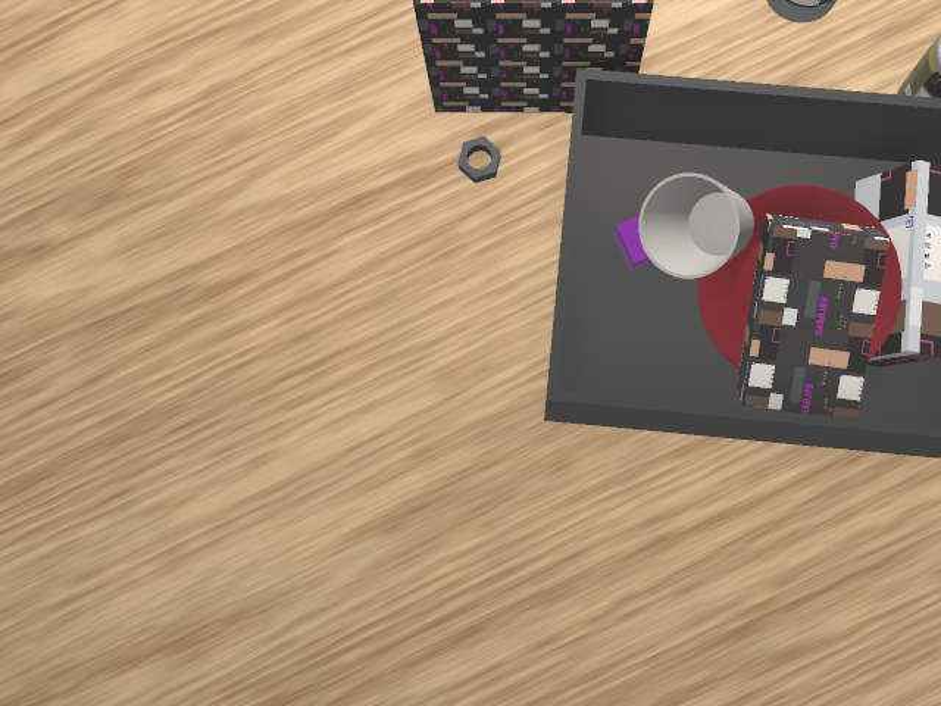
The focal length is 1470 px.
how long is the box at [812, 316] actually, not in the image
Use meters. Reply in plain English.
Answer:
0.17 m end to end.
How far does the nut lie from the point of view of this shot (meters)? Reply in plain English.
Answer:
Roughly 1.47 m from the viewpoint.
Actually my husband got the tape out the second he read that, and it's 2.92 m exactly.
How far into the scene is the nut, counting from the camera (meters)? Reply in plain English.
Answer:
2.92 m, as you mentioned.
